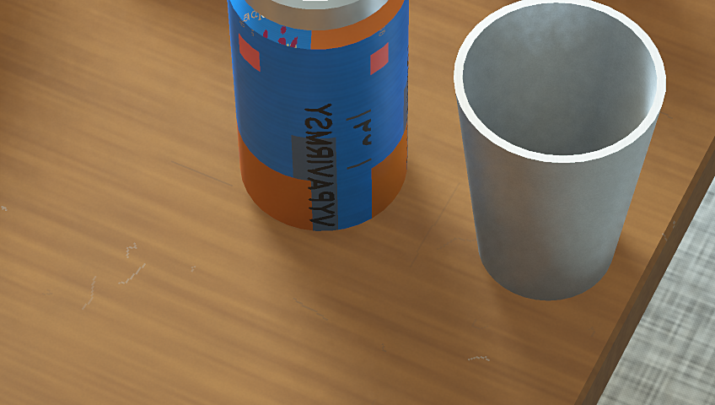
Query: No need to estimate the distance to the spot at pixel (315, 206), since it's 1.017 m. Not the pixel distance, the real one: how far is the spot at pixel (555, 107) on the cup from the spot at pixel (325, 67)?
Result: 0.106 m
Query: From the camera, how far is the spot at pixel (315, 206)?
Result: 1.017 m
